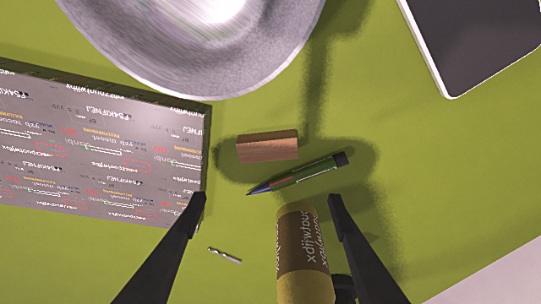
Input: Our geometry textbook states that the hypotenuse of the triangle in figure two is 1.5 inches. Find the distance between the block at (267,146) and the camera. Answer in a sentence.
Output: The distance from the camera to the block at (267,146) is 7.5 inches.
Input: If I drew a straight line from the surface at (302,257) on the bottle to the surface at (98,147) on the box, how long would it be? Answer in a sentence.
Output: Between the surface at (302,257) on the bottle and the surface at (98,147) on the box, the distance is 8.9 inches.
